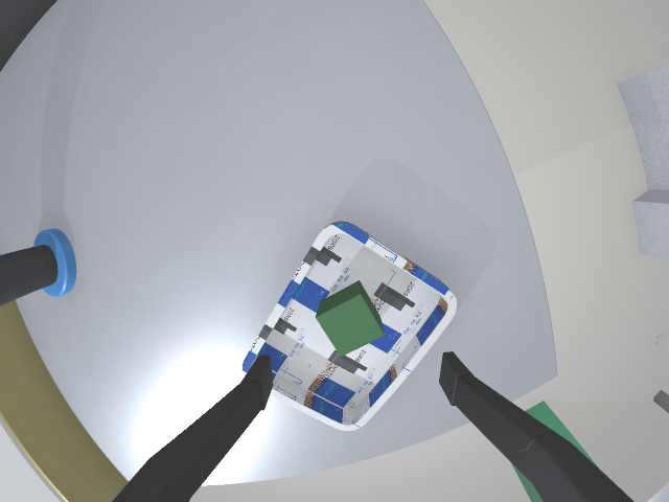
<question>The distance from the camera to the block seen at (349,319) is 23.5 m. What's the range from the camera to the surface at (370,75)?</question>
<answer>24.3 cm.</answer>
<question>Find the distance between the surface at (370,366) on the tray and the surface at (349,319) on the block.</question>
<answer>8.2 cm.</answer>
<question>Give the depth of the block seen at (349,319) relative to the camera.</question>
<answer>About 23.5 cm, going by the photo. Is 23.5 m a typo?</answer>
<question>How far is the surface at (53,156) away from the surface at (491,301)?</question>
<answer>55 cm.</answer>
